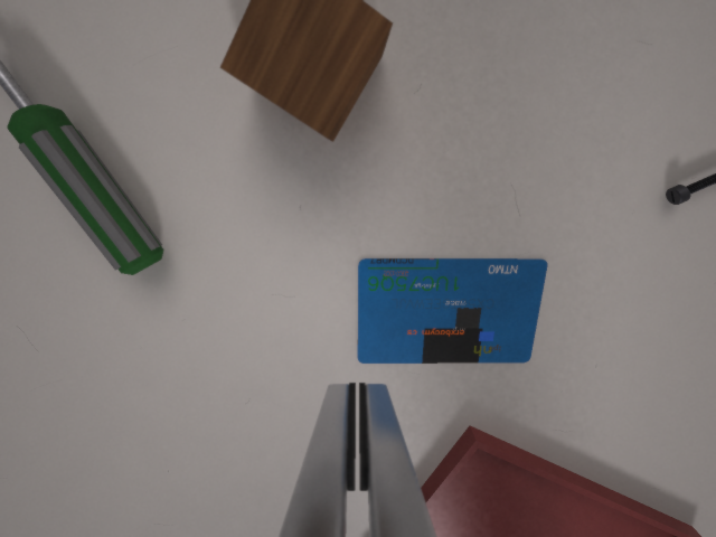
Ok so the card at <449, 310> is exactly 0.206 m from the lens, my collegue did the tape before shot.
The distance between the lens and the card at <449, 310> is 0.206 m.
